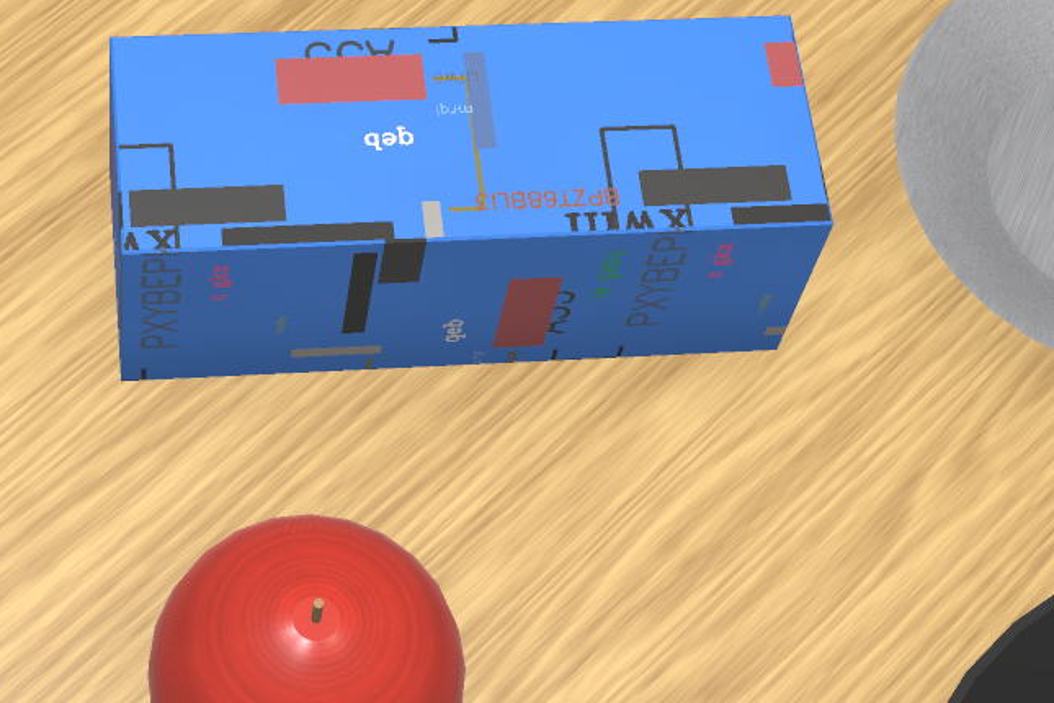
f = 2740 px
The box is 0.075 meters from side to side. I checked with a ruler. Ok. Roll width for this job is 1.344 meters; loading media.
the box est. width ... 0.075 meters.
